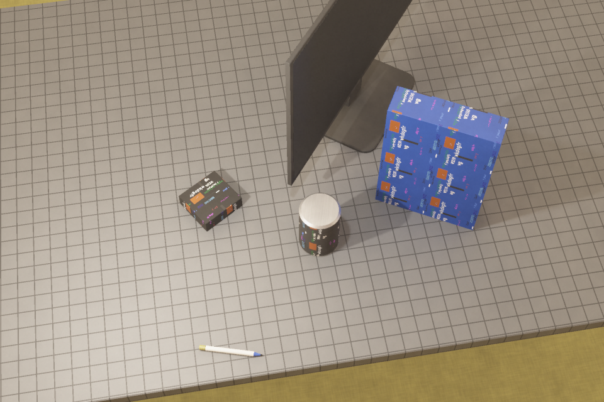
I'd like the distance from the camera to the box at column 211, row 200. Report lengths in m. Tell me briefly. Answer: 1.72 meters.
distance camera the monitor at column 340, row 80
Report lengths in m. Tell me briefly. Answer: 1.69 meters from the camera.
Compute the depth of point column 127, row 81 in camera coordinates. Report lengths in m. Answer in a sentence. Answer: The camera is 1.9 meters from point column 127, row 81.
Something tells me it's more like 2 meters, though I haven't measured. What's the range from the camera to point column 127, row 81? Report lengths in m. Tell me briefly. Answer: Roughly 1.9 meters.
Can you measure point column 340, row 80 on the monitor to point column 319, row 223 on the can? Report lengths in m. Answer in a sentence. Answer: It comes to 0.27 meters.
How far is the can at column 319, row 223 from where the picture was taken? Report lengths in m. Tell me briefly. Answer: Estimated at 1.61 meters.
